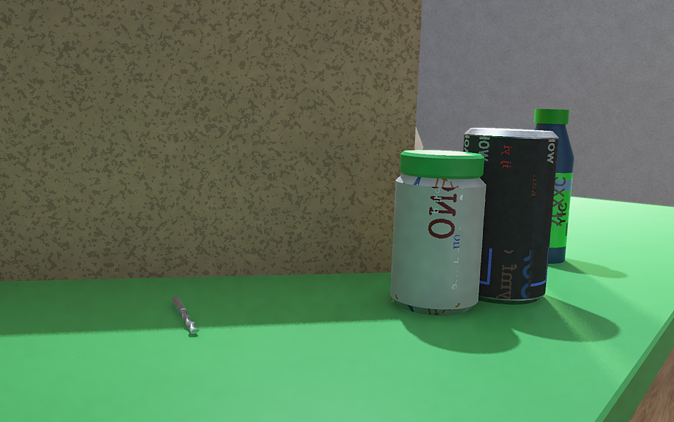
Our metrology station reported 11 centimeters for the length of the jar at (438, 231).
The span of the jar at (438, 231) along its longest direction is 11 centimeters.
